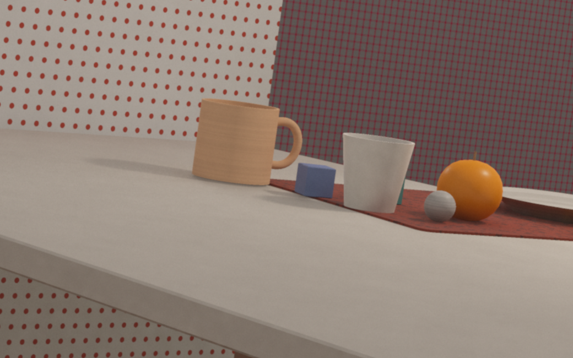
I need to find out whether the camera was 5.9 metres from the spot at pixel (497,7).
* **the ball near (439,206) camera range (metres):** 2.1
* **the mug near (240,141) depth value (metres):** 2.2
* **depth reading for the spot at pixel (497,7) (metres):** 6.7
